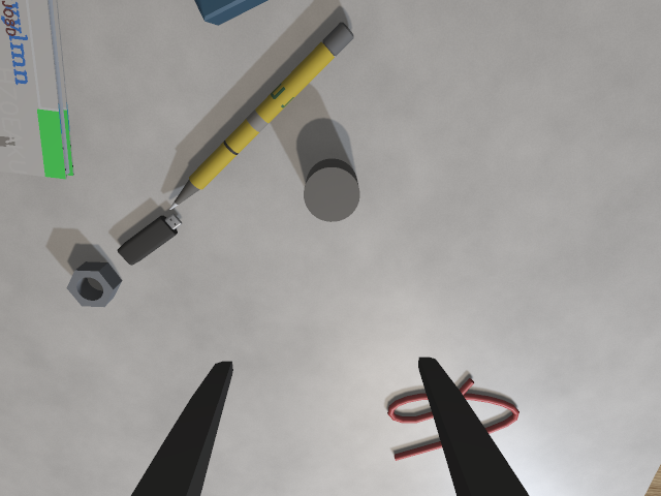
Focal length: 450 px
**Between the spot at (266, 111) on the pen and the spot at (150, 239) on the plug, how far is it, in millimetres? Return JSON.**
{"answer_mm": 109}

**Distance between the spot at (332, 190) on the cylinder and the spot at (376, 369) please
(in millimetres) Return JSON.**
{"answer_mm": 145}

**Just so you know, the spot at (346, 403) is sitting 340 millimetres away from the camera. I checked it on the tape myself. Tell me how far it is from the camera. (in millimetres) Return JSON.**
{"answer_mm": 340}

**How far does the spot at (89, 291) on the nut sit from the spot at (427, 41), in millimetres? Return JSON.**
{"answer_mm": 260}

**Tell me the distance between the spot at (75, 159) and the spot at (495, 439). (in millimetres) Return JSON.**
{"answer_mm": 357}

